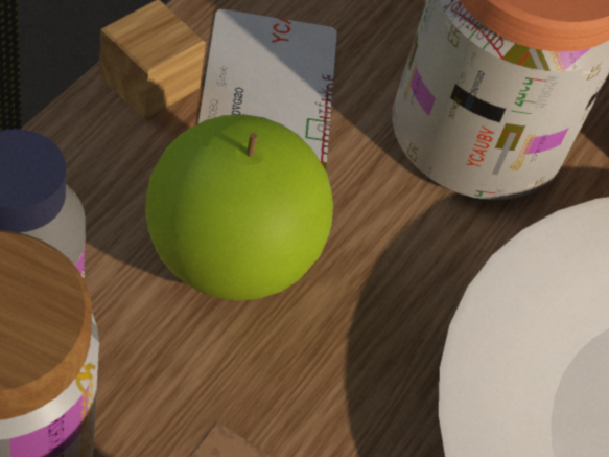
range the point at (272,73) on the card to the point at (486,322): 150 millimetres
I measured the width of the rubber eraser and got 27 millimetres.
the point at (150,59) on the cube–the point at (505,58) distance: 140 millimetres
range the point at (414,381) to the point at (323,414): 38 millimetres
